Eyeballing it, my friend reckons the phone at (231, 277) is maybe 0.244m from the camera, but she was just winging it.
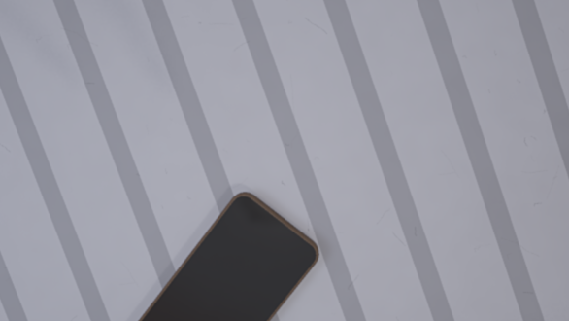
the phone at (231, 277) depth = 0.264m
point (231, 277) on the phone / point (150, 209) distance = 0.075m
